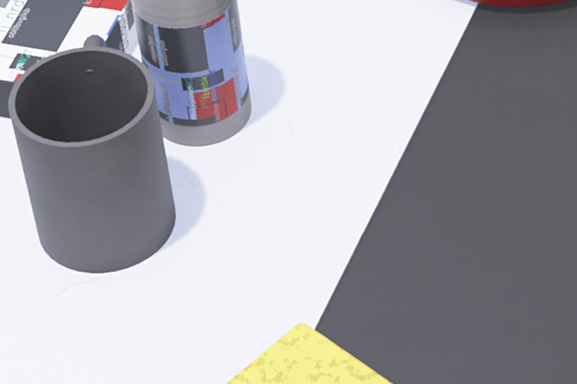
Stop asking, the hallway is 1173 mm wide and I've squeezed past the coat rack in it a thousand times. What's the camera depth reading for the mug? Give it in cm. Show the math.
True span ≈ 11.2 cm
Opposite edges: (70, 48), (121, 270)
Span in the image = √((121 - 70)² + (270 - 48)²) = 228 px
Focal length ≈ 2270 px
Distance from the camera = focal length · true span / span in the image = 2270 · 11.2 / 228 = 111.5 cm
